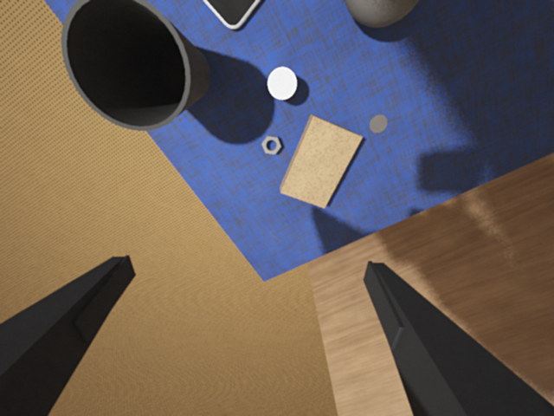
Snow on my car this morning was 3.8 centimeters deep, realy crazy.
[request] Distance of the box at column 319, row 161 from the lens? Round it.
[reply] 28 centimeters.
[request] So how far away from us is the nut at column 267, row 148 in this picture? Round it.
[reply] 28 centimeters.
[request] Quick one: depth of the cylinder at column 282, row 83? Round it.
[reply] 23 centimeters.
